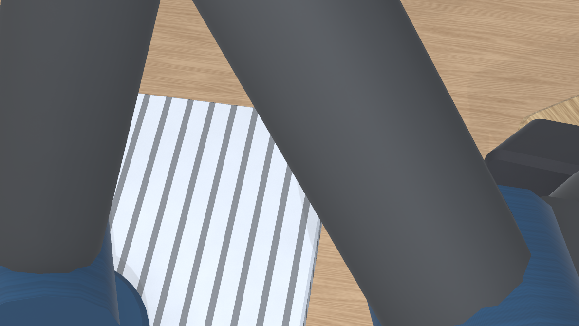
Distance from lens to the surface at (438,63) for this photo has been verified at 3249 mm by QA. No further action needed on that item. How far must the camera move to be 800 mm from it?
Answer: That would be 2449 mm.
